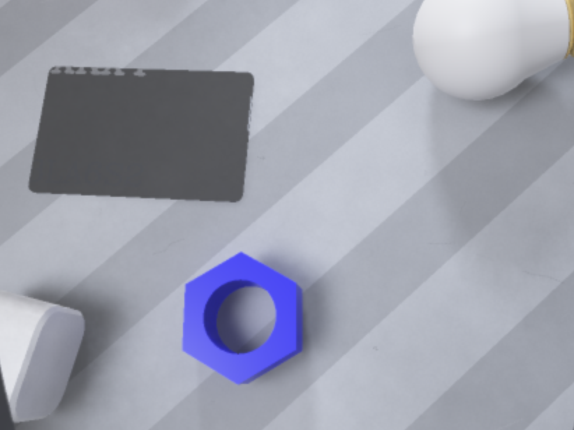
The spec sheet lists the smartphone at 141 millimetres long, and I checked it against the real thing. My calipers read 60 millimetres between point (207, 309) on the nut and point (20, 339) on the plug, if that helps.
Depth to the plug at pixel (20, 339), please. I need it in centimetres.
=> 22.7 cm
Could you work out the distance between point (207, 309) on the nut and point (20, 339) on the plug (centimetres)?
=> 6 cm
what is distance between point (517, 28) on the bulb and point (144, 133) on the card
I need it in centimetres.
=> 14.6 cm
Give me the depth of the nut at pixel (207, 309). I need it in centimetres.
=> 24.2 cm
